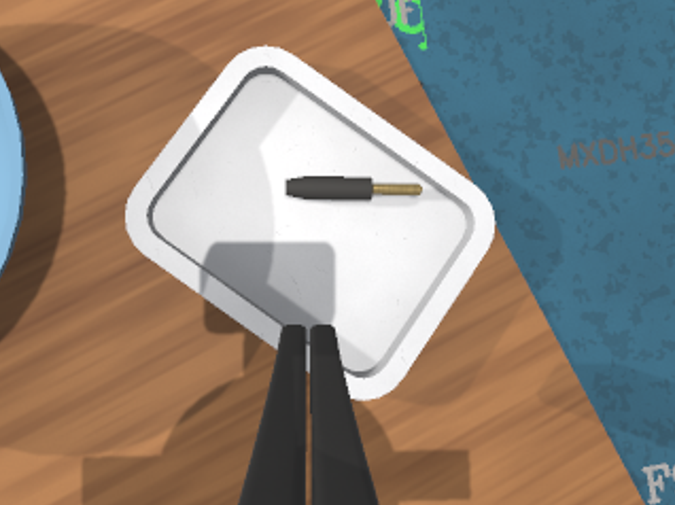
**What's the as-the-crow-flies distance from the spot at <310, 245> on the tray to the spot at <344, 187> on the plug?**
I'd say 24 millimeters.

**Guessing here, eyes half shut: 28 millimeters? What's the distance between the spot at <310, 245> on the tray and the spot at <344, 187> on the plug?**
I get 24 millimeters.

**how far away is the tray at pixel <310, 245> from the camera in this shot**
About 192 millimeters.

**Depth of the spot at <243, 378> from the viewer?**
Estimated at 194 millimeters.

